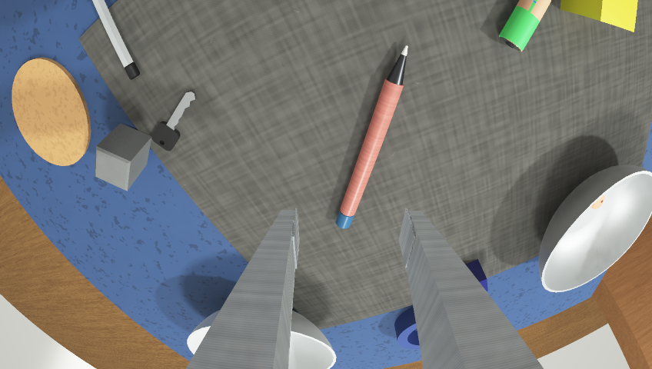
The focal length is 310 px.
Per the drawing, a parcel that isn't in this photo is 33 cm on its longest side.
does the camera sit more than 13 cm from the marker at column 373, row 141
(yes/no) Yes
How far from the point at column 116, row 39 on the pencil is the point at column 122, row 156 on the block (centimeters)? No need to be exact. 8 cm
